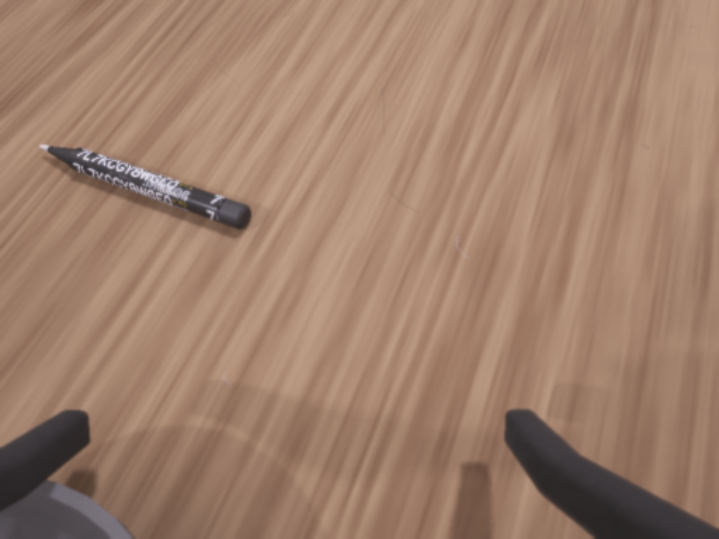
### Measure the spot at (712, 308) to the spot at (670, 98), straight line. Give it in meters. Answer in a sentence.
A straight line from the spot at (712, 308) to the spot at (670, 98) would be 0.095 metres long.

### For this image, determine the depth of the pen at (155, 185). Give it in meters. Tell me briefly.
The pen at (155, 185) is at a depth of 0.171 metres.

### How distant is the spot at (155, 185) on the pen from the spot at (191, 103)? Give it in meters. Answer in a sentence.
In the real scene, the spot at (155, 185) on the pen and the spot at (191, 103) are separated by 0.051 metres, point to point.

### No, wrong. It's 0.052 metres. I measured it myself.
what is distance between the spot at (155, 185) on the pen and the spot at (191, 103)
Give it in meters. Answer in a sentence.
As the crow flies, the spot at (155, 185) on the pen to the spot at (191, 103) is 0.052 metres.

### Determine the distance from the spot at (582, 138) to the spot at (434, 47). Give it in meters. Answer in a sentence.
The segment joining the spot at (582, 138) and the spot at (434, 47) has a length of 0.079 metres.

